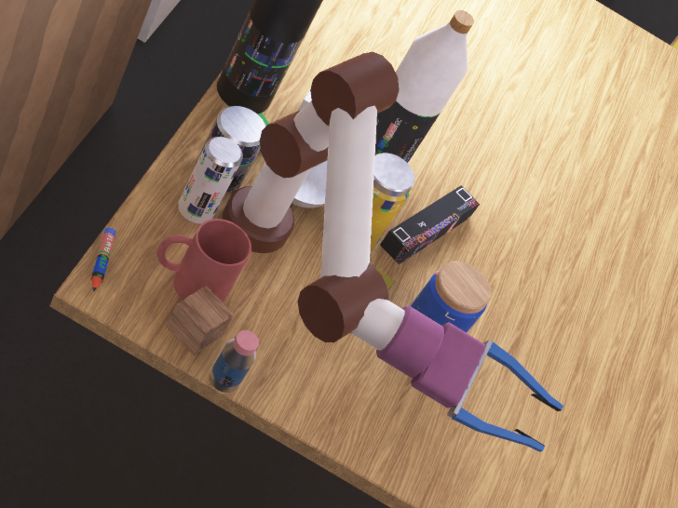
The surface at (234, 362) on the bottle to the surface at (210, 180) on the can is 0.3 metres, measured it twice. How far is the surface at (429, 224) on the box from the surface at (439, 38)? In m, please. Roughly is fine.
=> Straight line: 0.3 metres.
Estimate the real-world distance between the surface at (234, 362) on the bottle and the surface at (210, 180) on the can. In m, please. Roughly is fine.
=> 0.3 metres, as you mentioned.
